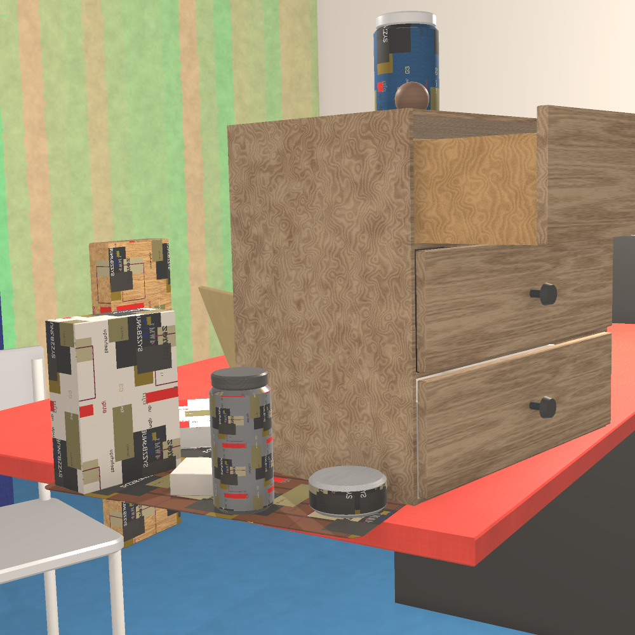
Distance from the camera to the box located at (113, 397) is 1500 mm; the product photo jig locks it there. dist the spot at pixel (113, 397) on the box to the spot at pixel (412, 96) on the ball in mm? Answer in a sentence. A straight line from the spot at pixel (113, 397) on the box to the spot at pixel (412, 96) on the ball would be 643 mm long.
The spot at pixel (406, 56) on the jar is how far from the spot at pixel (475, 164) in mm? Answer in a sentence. Measured in 3D, the distance from the spot at pixel (406, 56) on the jar to the spot at pixel (475, 164) is 348 mm.
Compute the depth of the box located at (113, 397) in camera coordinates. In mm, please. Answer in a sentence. The box located at (113, 397) has a depth from the camera of 1500 mm.
